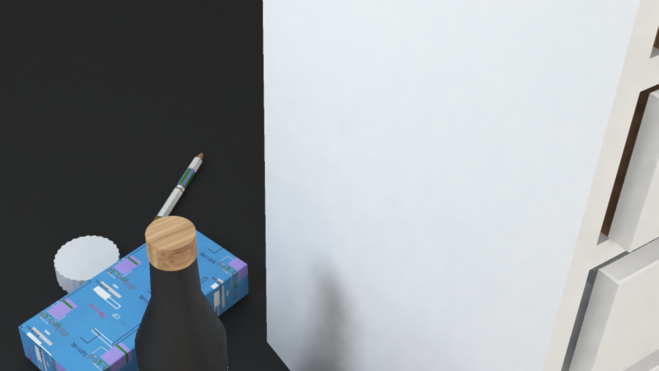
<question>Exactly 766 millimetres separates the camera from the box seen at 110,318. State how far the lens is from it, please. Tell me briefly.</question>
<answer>From what you told me, 766 millimetres.</answer>
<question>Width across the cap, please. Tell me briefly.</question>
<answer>61 millimetres</answer>
